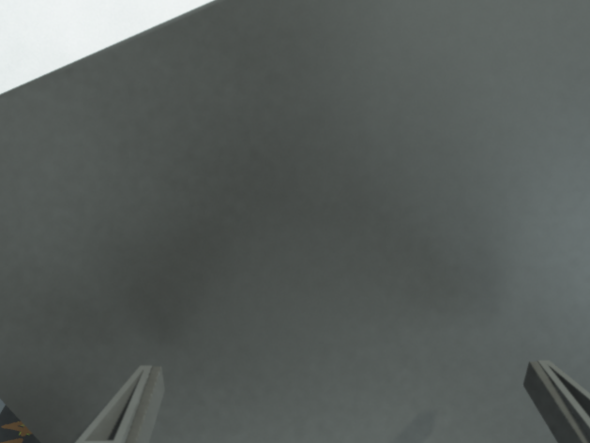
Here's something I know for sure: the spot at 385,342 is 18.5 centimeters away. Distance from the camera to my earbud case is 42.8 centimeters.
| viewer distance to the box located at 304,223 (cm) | 16.1 |
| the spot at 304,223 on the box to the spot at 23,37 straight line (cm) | 16 |
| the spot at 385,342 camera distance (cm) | 18.5 |
